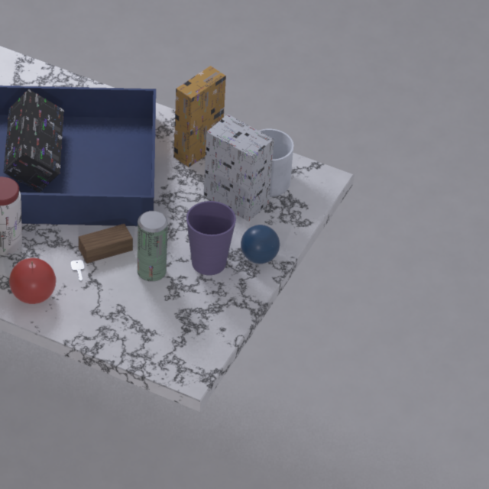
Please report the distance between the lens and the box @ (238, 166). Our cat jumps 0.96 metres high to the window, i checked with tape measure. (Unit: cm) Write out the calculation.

True size ≈ 17.5 cm
Edges: (234, 211), (241, 121)
Size in pixels = √((241 - 234)² + (211 - 121)²) = 90 px
Focal length ≈ 2190 px
Distance = focal length · true size / size in pixels = 2190 · 17.5 / 90 = 425.8 cm
